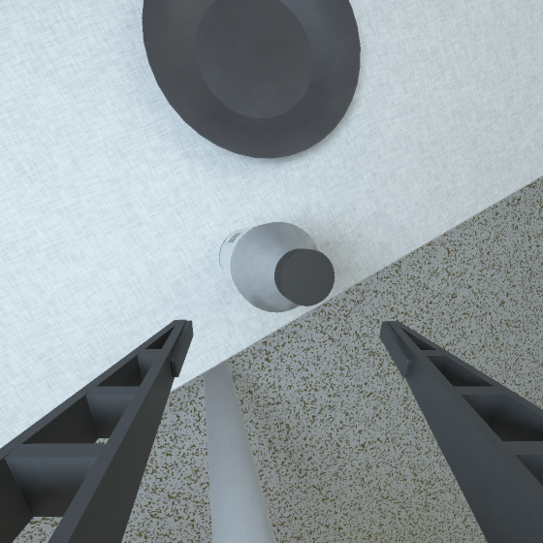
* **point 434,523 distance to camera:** 1540 mm
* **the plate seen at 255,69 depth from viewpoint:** 323 mm
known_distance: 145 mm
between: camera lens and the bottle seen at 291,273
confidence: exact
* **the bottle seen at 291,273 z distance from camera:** 145 mm
